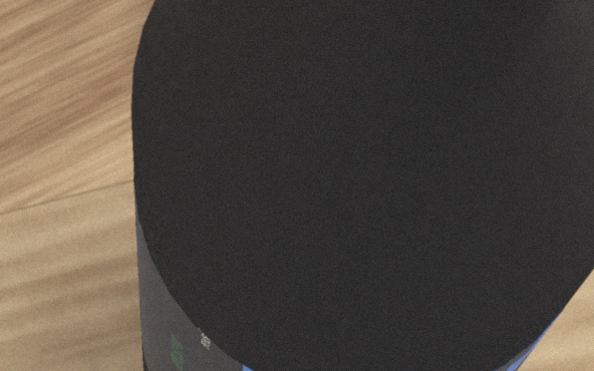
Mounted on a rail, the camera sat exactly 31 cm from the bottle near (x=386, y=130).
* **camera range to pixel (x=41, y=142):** 84.8 cm
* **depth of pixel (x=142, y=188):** 36.8 cm
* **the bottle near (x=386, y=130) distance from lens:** 31 cm
